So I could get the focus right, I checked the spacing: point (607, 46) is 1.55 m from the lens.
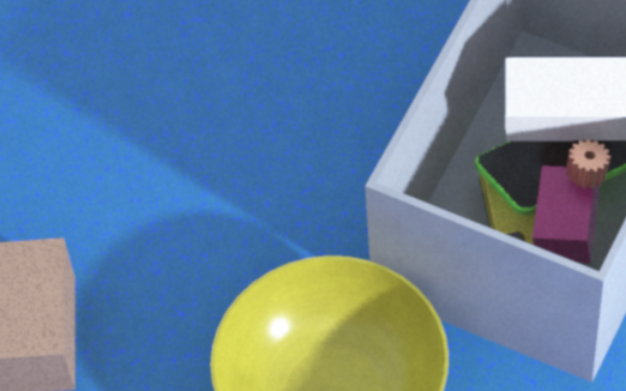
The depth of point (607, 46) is 1.55 m.
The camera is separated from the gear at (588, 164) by 1.41 m.
